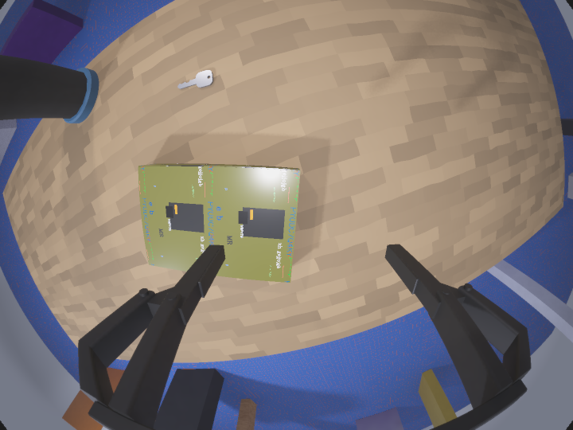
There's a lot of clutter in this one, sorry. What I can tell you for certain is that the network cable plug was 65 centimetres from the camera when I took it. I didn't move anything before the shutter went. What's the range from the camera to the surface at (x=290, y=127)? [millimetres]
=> 225
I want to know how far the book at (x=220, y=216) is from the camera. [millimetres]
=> 221
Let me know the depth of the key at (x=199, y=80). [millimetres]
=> 205
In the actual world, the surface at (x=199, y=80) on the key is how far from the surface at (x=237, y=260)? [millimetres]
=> 211
